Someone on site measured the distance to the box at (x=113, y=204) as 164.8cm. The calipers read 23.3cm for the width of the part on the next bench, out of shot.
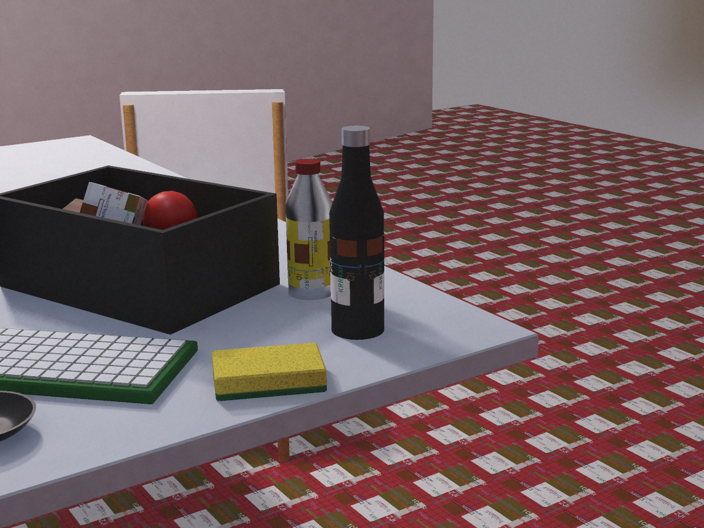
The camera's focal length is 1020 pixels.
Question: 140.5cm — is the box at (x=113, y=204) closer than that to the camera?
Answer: no

